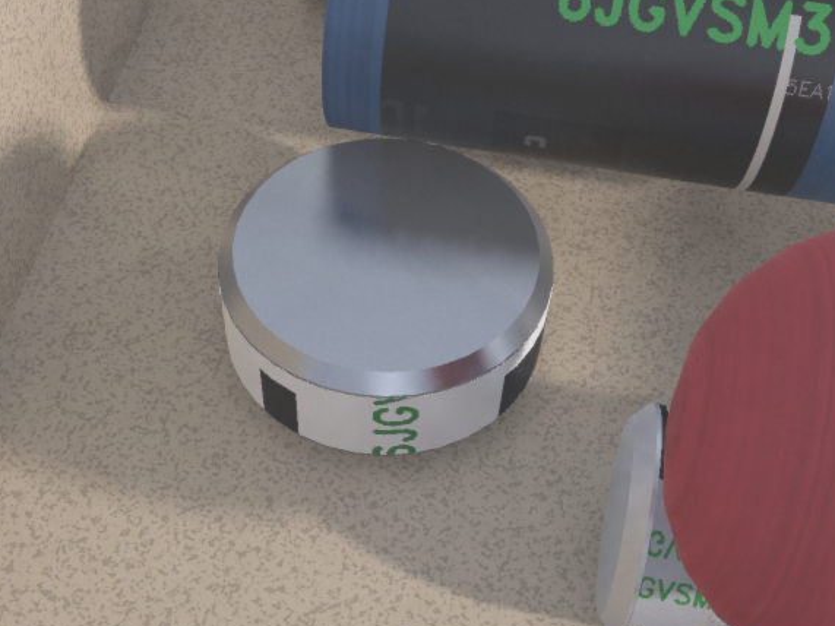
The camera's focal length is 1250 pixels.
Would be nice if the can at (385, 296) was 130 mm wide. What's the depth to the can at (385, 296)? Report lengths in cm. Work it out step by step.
Physical size ≈ 8.1 cm
Opposite edges: (221, 296), (550, 296)
Size in the image = 550 − 221 = 329 px
Depth = focal length × physical size ÷ size in the image = 1250 × 8.1 ÷ 329 = 30.8 cm
